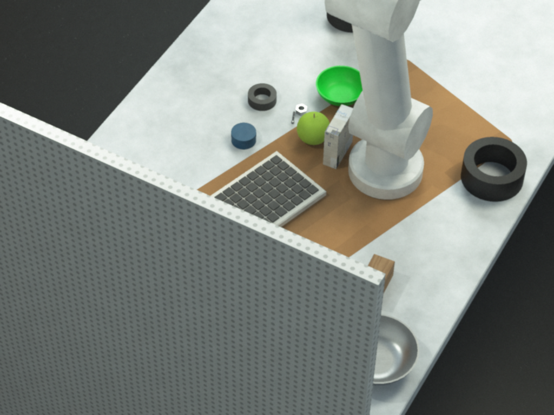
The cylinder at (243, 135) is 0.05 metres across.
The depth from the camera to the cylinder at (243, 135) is 2.98 metres.
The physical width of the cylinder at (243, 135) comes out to 0.05 metres.
